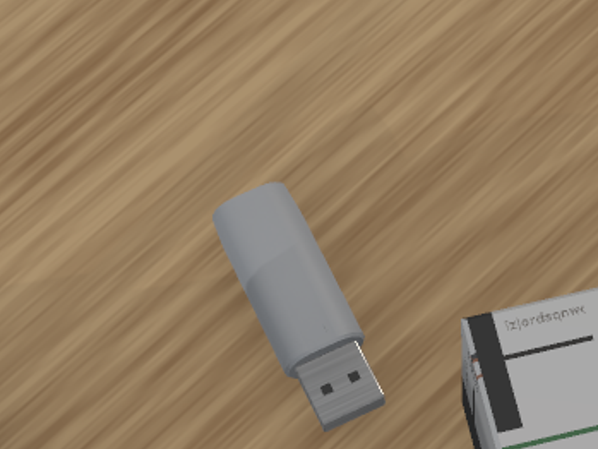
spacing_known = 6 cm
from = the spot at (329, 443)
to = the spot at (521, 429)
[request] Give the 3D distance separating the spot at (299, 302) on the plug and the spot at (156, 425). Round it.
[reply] 4 cm
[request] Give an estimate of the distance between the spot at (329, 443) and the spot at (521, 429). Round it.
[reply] 6 cm
